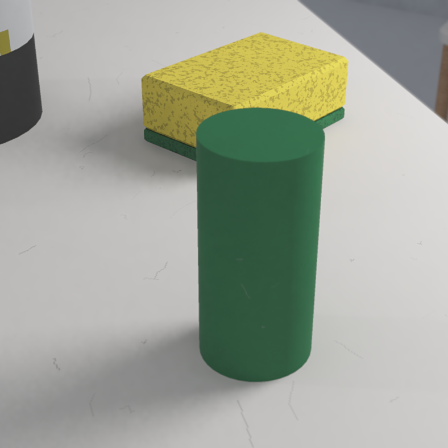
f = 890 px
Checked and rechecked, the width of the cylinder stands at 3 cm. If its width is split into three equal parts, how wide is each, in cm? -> 1 centimeter
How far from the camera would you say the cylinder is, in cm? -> approx. 21.3 centimeters
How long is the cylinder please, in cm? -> approx. 7.2 centimeters
